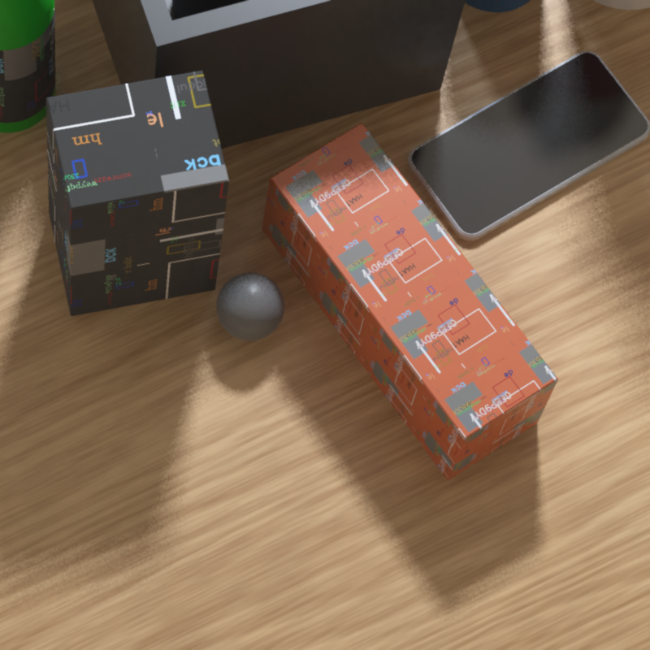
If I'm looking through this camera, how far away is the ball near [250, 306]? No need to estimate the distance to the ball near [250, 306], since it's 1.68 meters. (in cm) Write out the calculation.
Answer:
Distance from the camera ≈ 168.0 cm (your figure)
So the depth is 168.0 cm.
